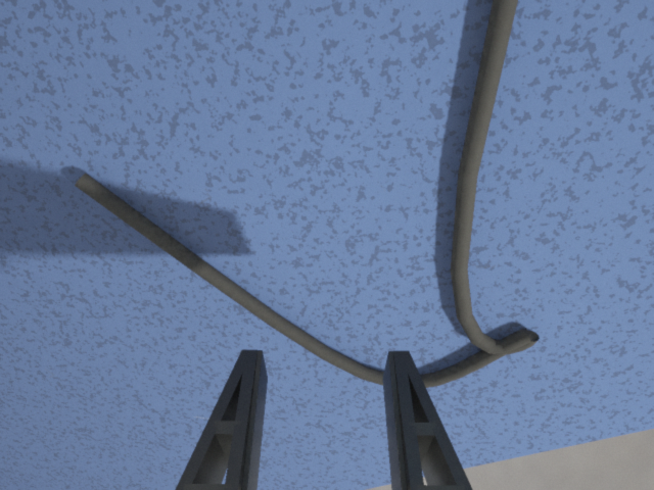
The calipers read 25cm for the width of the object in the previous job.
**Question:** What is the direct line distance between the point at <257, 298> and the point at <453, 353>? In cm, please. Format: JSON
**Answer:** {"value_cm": 8.3}

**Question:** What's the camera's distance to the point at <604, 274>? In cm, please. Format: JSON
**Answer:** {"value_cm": 15.7}

